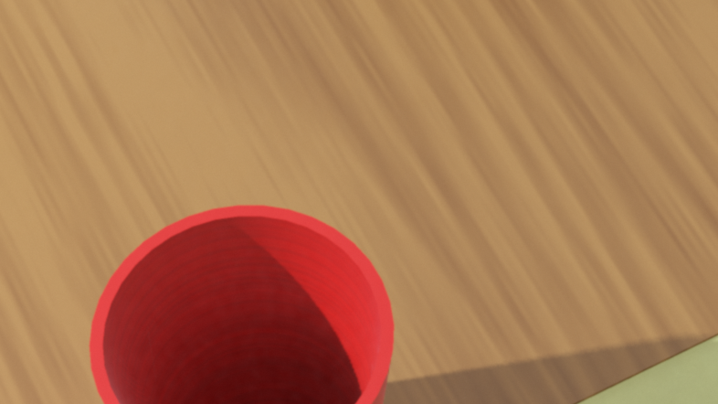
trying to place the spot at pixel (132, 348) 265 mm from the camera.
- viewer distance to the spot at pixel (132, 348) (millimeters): 534
